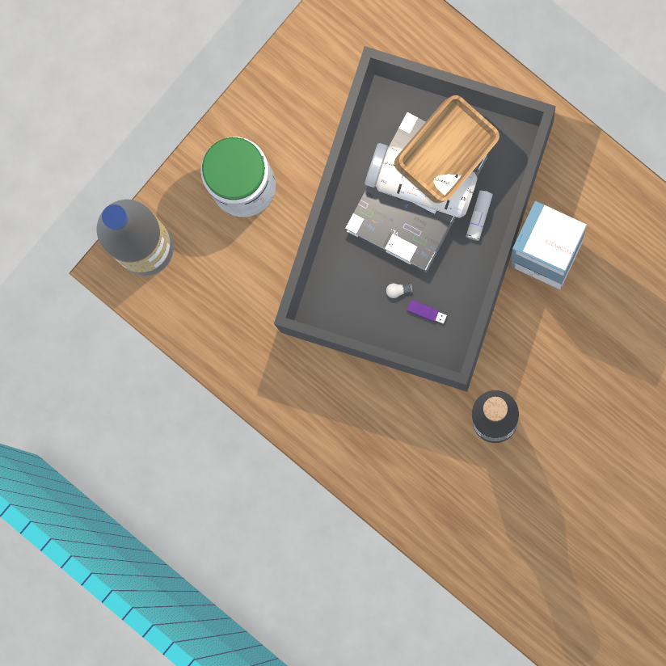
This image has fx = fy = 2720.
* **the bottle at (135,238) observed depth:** 3.41 metres
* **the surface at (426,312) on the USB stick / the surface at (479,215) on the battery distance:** 0.15 metres
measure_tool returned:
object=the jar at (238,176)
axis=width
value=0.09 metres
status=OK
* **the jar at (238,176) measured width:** 0.09 metres
